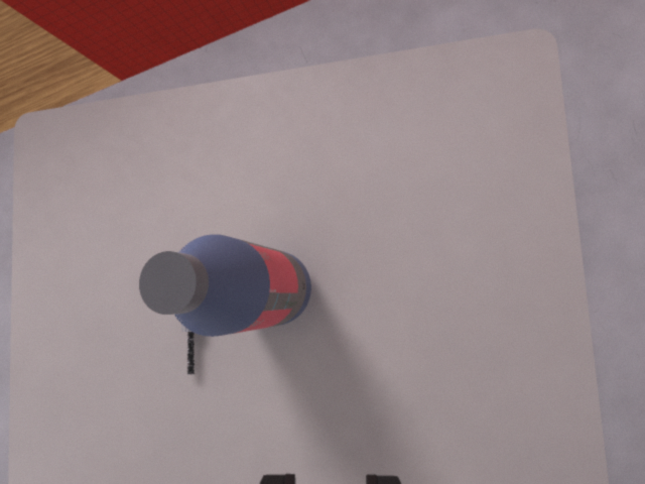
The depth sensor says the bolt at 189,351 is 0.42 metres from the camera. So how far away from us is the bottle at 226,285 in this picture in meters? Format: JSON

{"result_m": 0.278}

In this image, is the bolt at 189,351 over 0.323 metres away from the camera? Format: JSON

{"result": true}

